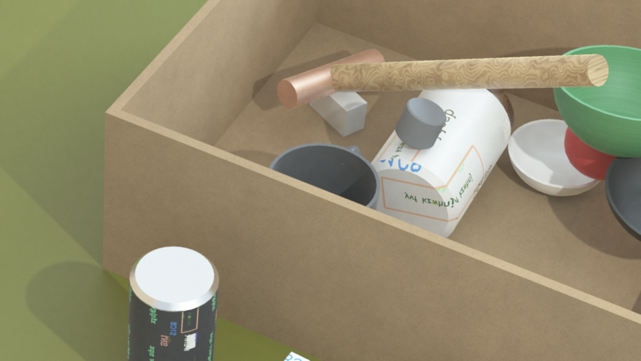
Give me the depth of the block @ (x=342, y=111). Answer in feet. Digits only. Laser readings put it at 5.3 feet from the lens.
5.3
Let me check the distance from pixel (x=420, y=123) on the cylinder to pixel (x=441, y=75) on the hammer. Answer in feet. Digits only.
0.2
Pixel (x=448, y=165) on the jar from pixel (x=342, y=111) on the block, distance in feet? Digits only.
0.5
